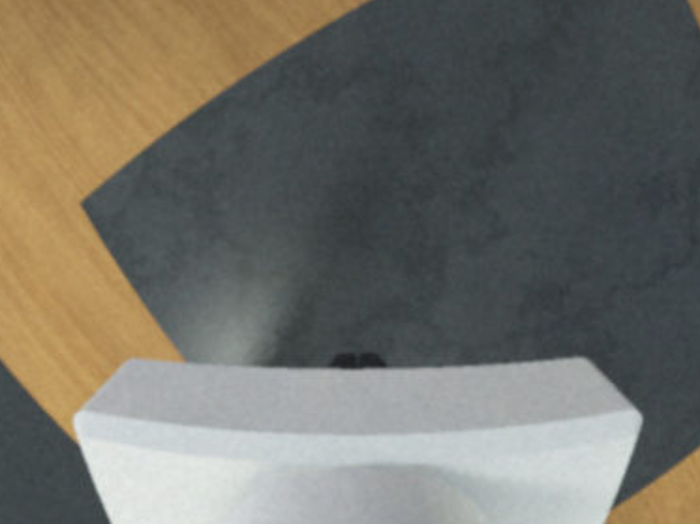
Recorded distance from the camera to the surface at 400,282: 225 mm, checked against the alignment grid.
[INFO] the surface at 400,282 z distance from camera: 225 mm.
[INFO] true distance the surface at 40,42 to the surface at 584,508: 298 mm.
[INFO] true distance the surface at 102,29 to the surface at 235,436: 225 mm.
